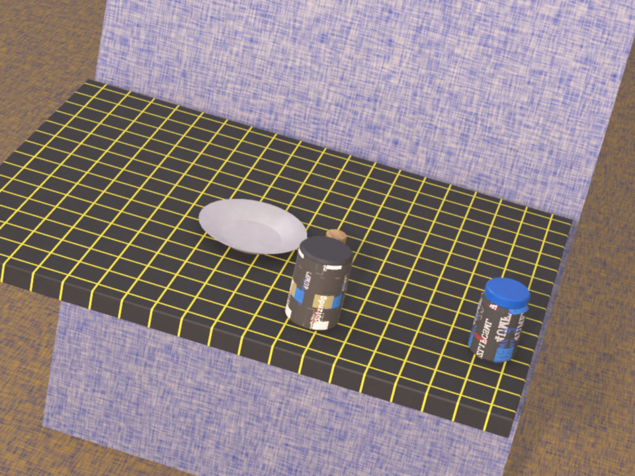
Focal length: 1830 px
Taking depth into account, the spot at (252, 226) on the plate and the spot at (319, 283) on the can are 0.9 ft apart.
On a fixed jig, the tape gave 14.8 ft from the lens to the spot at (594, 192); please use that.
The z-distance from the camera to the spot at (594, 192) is 14.8 ft.
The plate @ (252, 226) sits 8.2 ft from the camera.
